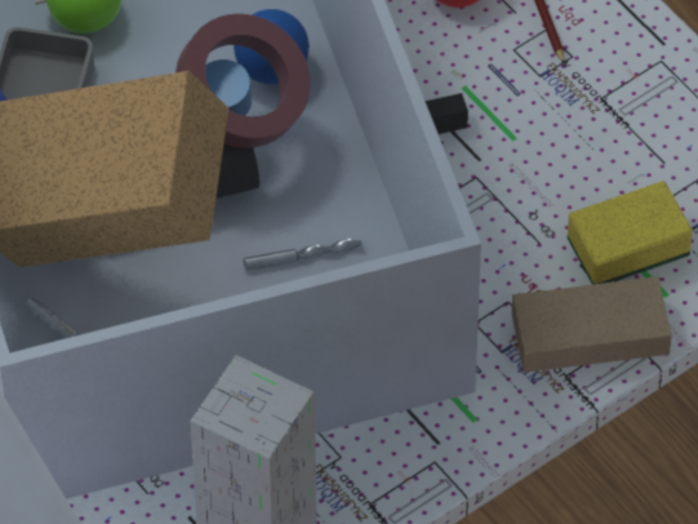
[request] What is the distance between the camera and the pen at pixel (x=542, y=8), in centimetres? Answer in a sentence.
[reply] The depth of the pen at pixel (x=542, y=8) is 397 cm.
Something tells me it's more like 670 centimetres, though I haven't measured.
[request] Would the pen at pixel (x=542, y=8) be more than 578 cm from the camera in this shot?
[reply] nope
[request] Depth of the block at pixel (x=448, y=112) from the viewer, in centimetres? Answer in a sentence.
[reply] The range from the camera to the block at pixel (x=448, y=112) is 388 cm.
